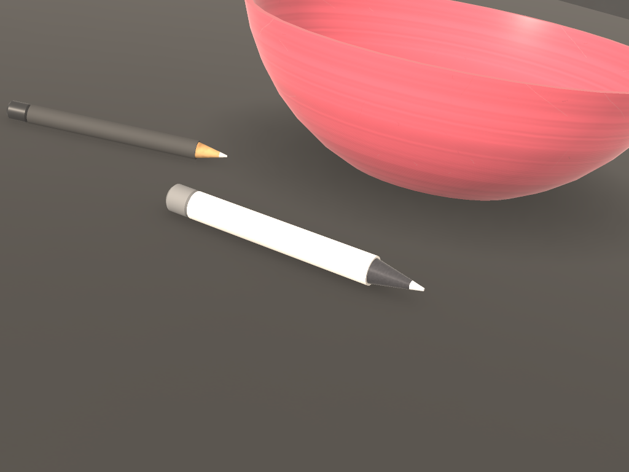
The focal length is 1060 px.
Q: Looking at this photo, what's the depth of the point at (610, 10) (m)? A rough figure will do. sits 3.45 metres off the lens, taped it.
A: Depth: 3.45 metres.
